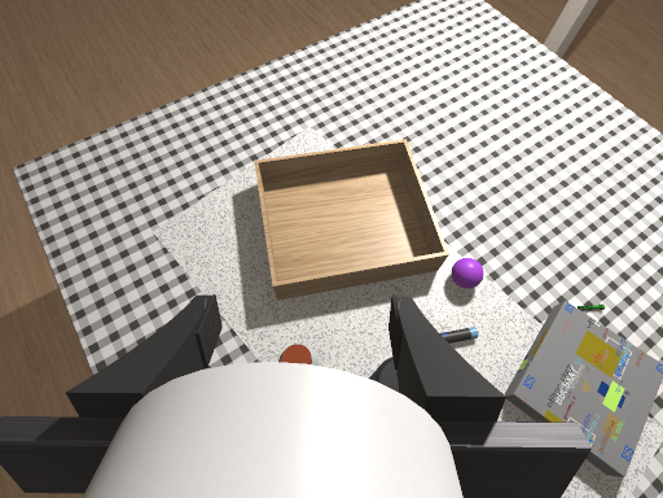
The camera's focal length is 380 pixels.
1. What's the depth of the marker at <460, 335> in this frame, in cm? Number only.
49.5
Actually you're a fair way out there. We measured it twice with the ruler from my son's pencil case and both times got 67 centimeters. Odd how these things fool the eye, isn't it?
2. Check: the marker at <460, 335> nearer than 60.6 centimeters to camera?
no
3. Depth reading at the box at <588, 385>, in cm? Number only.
61.9
